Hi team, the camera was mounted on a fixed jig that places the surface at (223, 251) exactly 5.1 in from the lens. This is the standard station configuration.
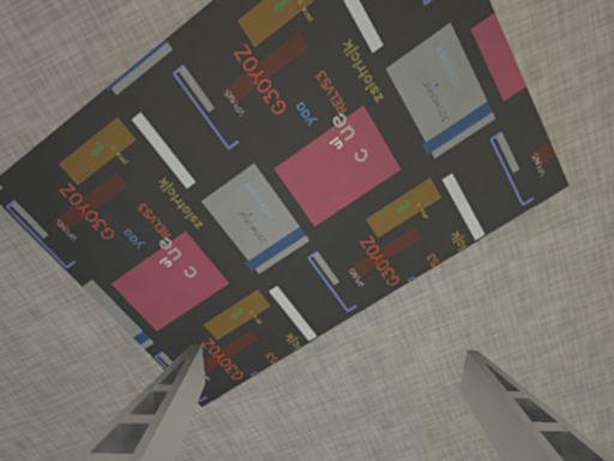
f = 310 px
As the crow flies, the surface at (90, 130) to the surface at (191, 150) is 1.4 in.
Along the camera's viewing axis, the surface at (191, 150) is 4.6 in out.
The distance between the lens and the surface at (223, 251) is 5.1 in.
